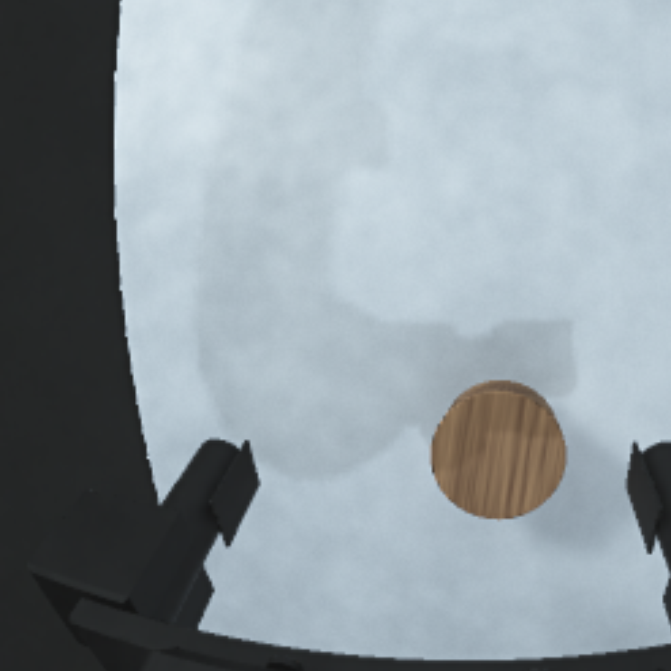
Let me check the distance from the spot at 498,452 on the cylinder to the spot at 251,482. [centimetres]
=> 8.3
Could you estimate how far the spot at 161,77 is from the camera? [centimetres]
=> 24.6
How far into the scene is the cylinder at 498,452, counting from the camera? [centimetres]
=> 17.4
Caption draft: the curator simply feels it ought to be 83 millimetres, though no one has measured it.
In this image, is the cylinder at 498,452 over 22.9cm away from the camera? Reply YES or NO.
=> NO
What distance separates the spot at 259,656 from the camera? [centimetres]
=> 7.6
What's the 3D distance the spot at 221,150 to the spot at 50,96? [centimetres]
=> 29.8
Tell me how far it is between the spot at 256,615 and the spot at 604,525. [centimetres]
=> 15.7
